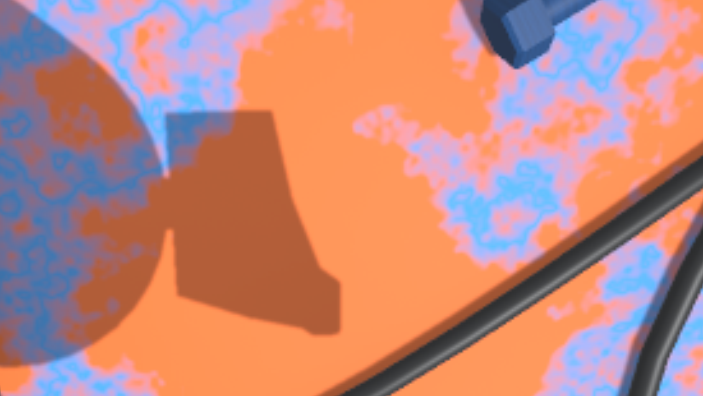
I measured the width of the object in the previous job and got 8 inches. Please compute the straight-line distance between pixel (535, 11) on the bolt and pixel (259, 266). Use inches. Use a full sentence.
The Euclidean distance from pixel (535, 11) on the bolt to pixel (259, 266) measures 3.3 inches.
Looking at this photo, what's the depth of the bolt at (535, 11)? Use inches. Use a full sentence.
The range from the camera to the bolt at (535, 11) is 6.1 inches.
